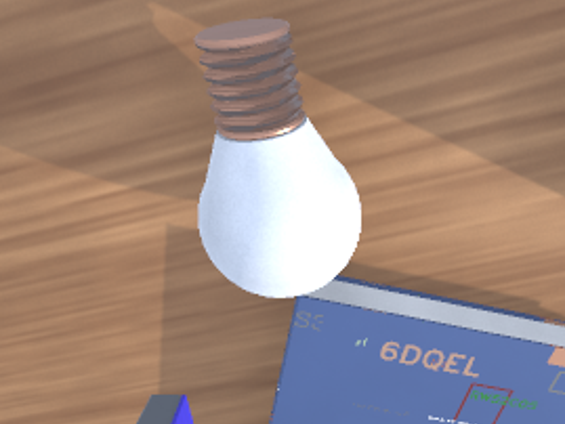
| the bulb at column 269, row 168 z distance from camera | 16 centimeters |
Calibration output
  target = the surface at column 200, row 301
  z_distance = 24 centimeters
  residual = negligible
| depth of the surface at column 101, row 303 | 25 centimeters |
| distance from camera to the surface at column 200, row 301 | 24 centimeters |
